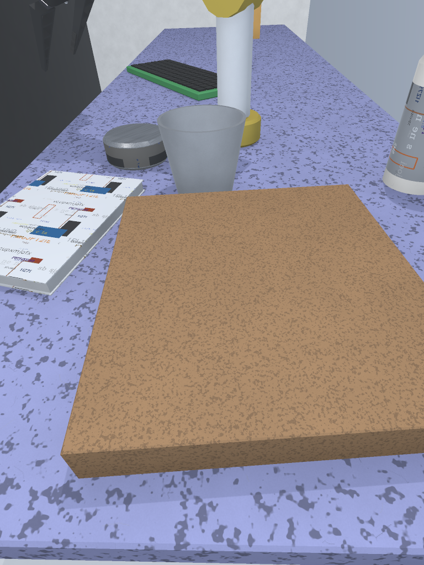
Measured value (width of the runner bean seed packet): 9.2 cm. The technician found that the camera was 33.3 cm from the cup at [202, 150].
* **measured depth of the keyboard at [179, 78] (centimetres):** 77.2
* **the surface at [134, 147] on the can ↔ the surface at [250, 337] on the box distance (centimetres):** 32.6
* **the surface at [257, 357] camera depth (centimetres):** 19.3
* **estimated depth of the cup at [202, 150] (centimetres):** 33.3
